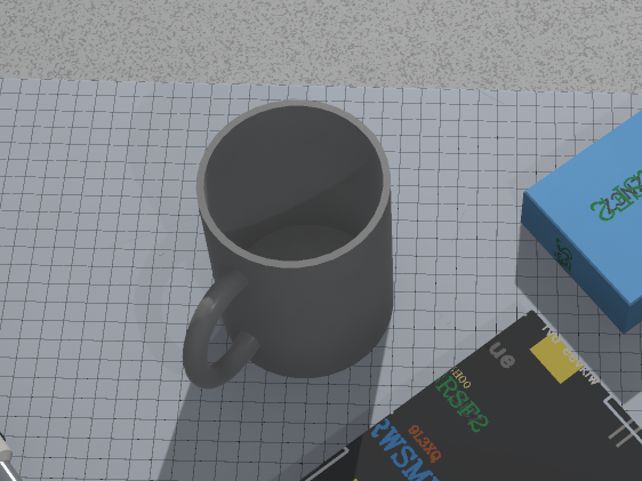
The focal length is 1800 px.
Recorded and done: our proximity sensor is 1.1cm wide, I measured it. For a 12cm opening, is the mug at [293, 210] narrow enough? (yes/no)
yes
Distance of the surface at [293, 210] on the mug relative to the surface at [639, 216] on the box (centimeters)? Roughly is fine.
15
